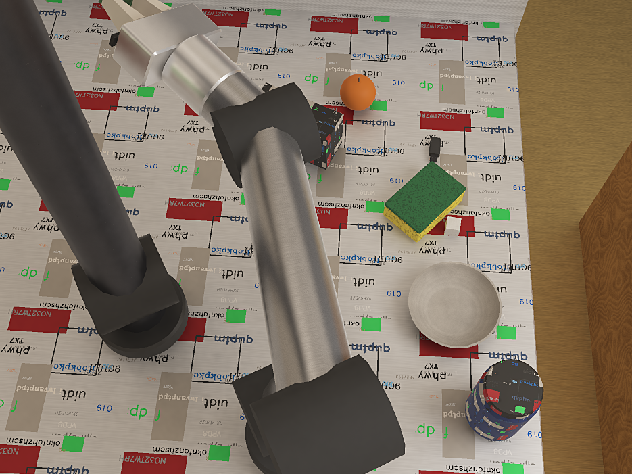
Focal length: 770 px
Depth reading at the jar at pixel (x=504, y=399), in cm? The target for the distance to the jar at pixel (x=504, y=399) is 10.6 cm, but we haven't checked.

94.7 cm.

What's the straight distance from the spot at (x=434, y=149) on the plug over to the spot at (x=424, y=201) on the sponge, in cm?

12.1 cm.

